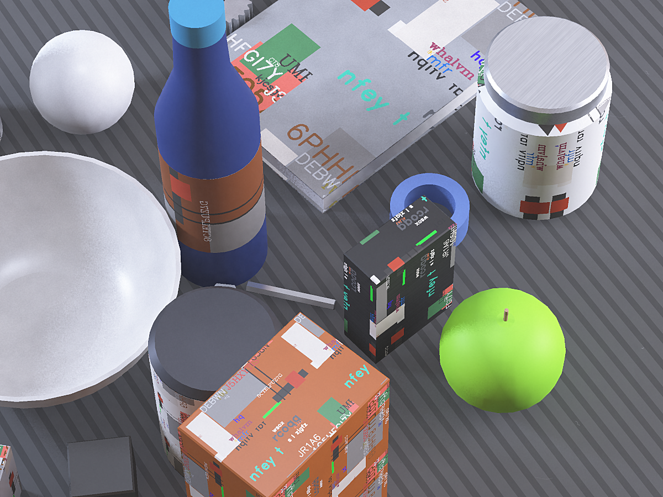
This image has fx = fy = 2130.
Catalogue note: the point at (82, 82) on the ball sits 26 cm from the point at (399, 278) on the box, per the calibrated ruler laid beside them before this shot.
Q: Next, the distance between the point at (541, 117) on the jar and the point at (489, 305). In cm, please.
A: about 12 cm
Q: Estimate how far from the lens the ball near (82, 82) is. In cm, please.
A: about 136.8 cm
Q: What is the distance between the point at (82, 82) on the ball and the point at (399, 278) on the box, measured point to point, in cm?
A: 26 cm
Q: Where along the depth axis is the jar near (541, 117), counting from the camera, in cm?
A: about 128.7 cm
